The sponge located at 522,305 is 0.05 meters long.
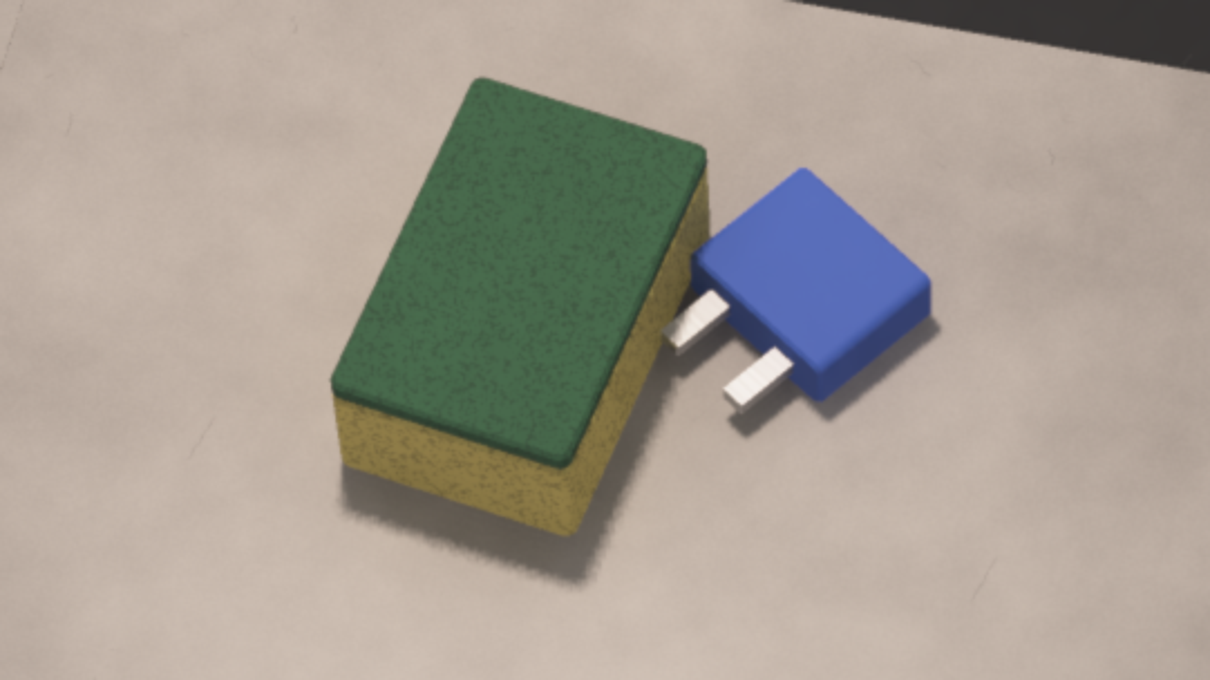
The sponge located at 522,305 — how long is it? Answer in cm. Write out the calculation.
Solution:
True span = 5.0 cm (from the question)
So the length is 5.0 cm.
